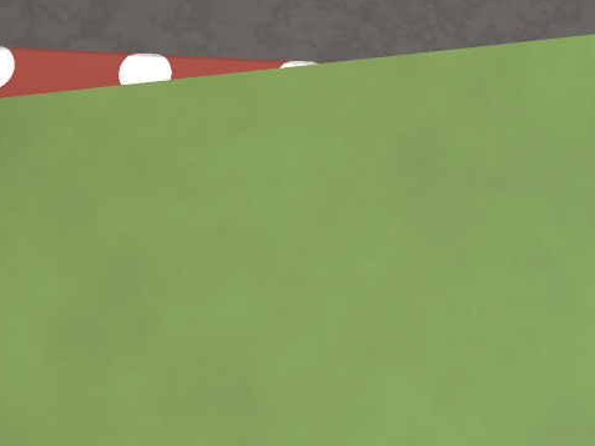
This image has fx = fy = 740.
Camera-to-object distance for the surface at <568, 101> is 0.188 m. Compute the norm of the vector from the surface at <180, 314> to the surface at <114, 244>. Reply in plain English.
I get 0.024 m.
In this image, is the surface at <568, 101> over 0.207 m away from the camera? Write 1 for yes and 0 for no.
0
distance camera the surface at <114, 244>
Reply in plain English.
0.18 m from the camera.
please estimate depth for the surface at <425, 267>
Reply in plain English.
Depth: 0.179 m.
